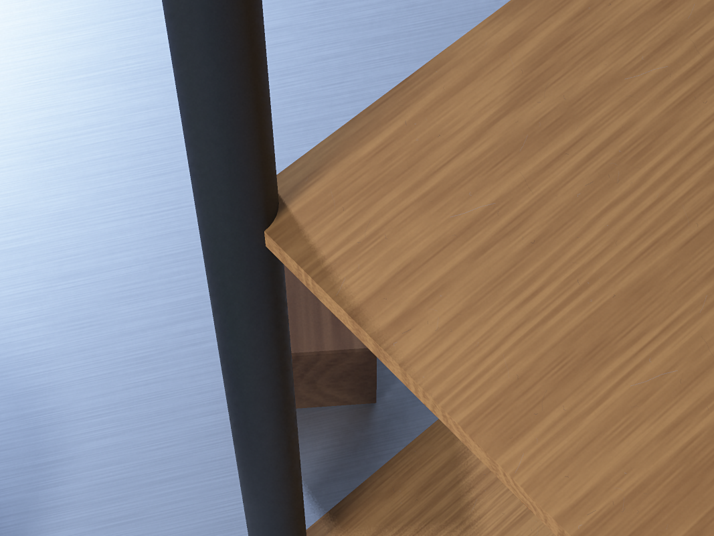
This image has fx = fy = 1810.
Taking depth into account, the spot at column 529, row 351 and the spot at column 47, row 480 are 11.7 inches apart.
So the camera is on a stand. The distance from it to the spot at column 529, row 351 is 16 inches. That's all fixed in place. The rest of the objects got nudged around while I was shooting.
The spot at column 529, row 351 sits 16 inches from the camera.
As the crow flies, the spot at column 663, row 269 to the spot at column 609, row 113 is 1.7 inches.
